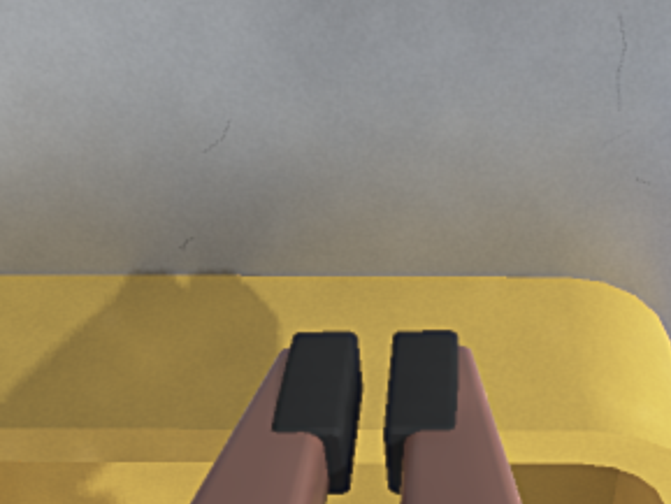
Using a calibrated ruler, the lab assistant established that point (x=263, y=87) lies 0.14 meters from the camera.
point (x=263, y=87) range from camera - 0.14 meters
